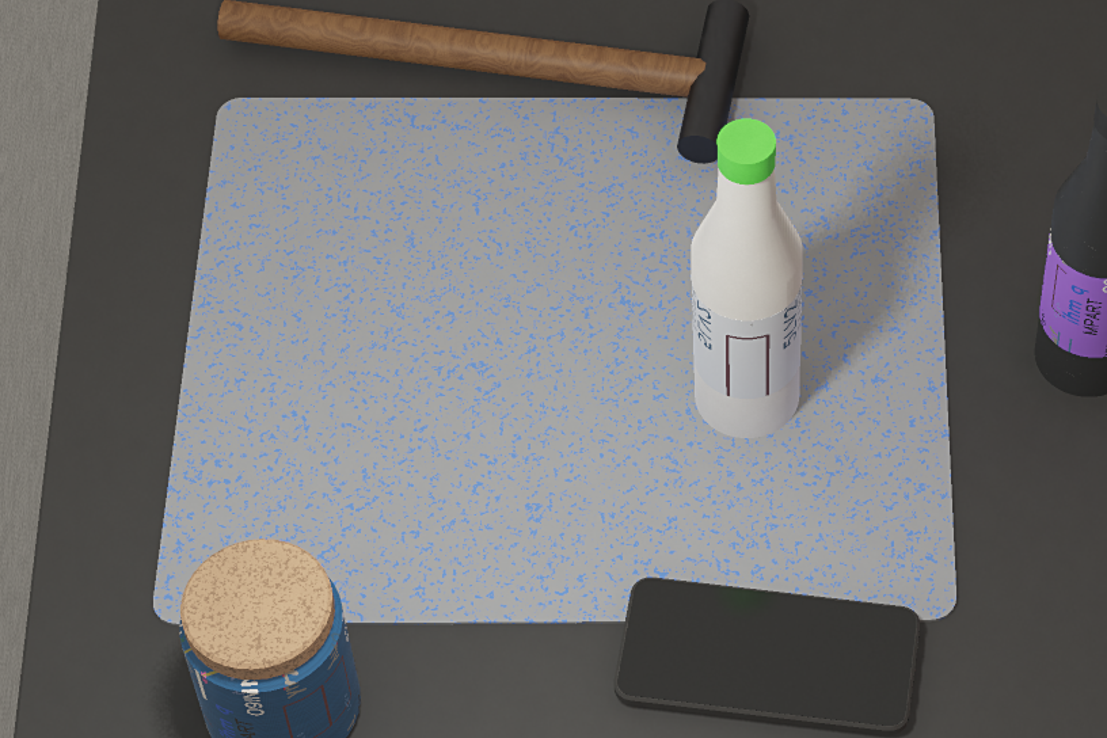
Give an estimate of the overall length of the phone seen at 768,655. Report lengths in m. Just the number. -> 0.16
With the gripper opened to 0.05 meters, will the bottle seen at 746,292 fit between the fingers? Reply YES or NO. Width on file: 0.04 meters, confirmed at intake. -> YES
